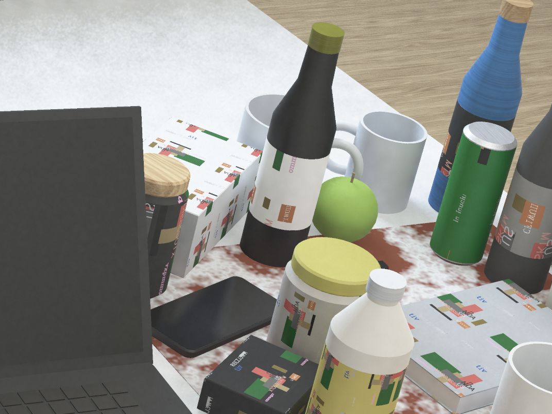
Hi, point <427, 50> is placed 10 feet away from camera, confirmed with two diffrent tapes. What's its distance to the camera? 10 feet
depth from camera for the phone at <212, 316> approx. 4.7 feet
